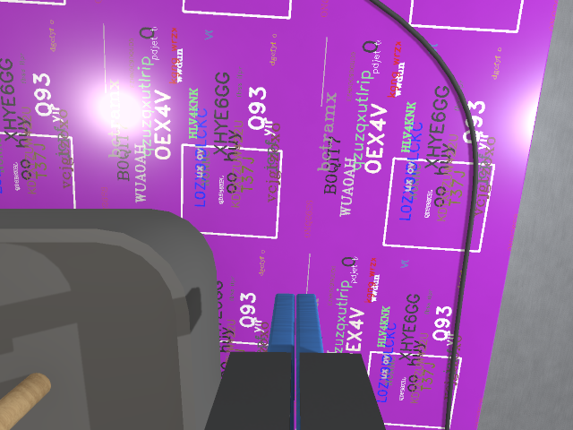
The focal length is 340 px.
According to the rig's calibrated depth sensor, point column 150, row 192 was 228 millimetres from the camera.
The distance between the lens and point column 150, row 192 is 228 millimetres.
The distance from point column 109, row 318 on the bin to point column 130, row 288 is 29 millimetres.
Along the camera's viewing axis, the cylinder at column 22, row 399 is 229 millimetres out.
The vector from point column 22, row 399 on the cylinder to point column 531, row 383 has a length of 1263 millimetres.
